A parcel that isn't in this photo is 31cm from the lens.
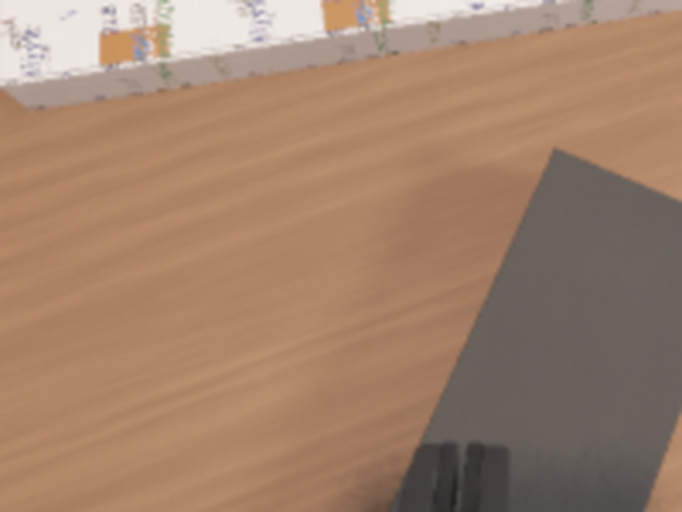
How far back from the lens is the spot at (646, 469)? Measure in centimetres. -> 19.9 cm
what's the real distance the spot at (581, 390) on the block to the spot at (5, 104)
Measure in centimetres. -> 17.4 cm
